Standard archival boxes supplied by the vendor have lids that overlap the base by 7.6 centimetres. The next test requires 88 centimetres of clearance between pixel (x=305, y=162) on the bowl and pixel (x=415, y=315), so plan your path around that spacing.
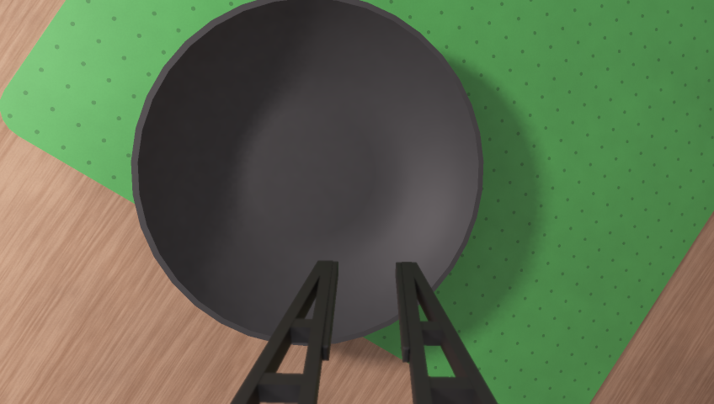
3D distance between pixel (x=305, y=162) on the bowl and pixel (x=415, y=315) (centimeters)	17
